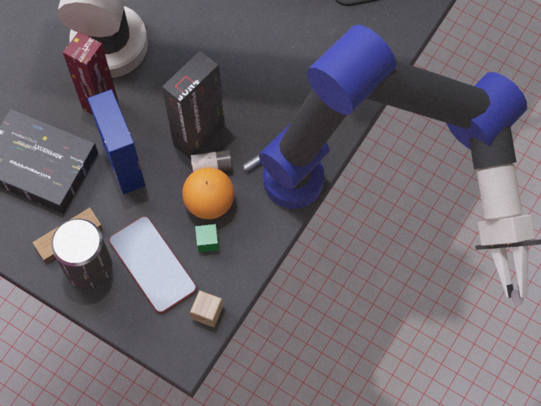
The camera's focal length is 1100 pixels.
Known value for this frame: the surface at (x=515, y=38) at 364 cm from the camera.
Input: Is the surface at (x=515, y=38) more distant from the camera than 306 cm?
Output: yes
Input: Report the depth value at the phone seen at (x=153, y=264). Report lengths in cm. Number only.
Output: 224
